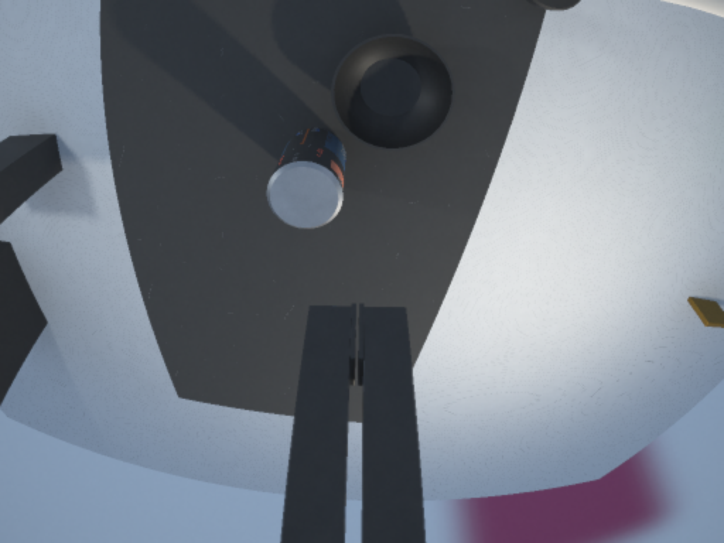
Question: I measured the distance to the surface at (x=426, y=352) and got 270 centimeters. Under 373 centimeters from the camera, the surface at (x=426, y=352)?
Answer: yes

